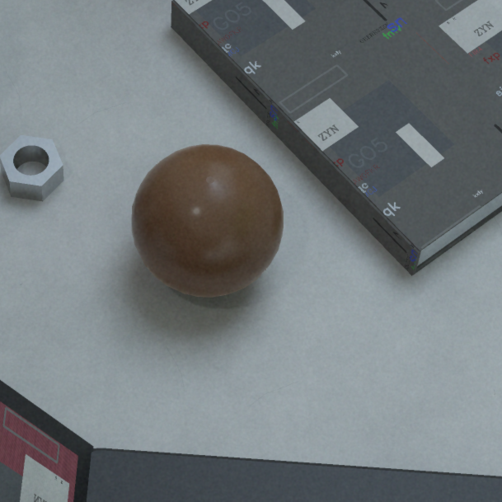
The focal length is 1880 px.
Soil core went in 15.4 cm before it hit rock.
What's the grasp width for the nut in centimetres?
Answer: Approx. 2.8 centimetres.
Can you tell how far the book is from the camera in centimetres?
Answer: Approx. 88.1 centimetres.
